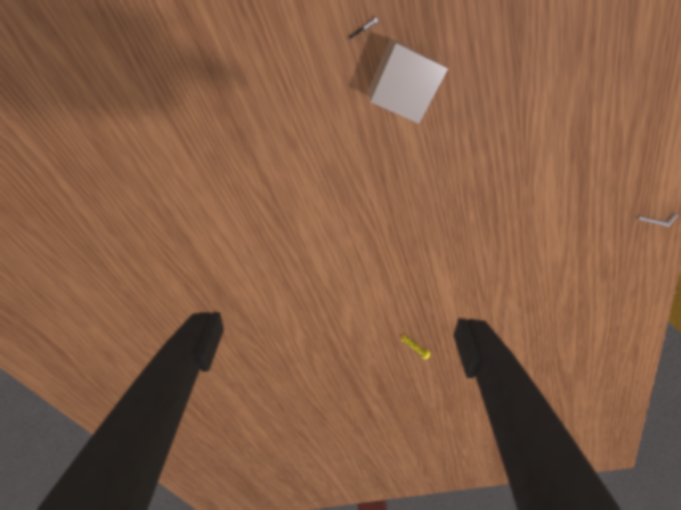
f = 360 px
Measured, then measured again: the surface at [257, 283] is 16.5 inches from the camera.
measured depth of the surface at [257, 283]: 16.5 inches
